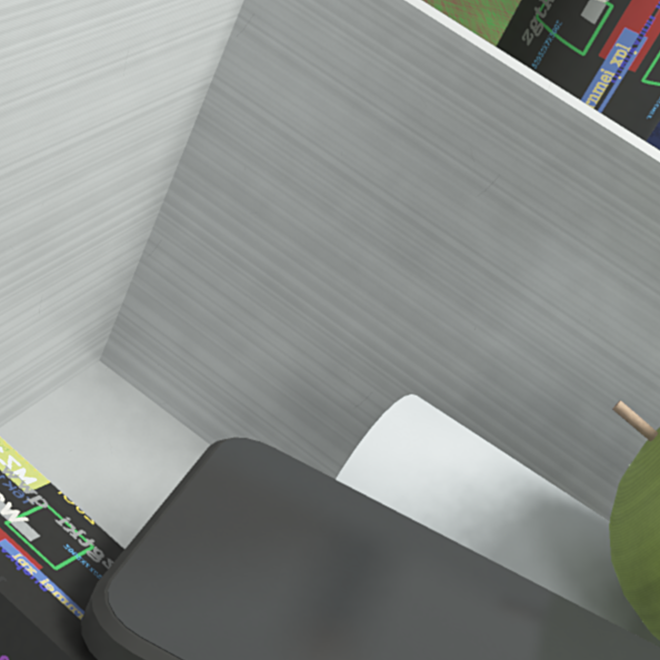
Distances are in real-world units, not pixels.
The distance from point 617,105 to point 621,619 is 0.29 m.
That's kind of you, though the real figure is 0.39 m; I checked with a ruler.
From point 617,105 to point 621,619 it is 0.39 m.
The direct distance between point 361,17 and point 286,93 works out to 0.05 m.
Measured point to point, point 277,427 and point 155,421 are 0.06 m apart.
